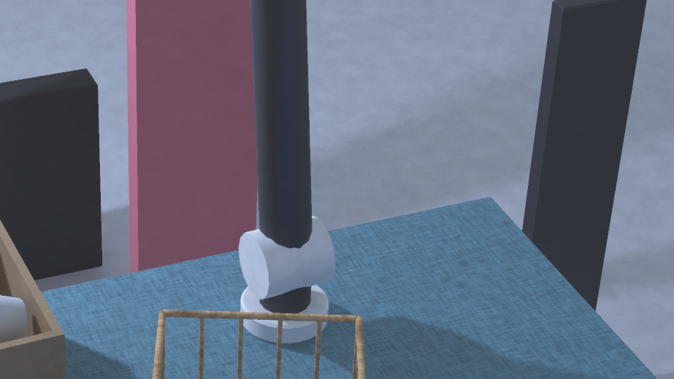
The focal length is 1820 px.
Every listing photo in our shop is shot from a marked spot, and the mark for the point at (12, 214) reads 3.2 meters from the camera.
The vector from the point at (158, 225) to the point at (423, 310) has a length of 0.9 meters.
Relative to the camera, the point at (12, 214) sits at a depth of 3.2 meters.
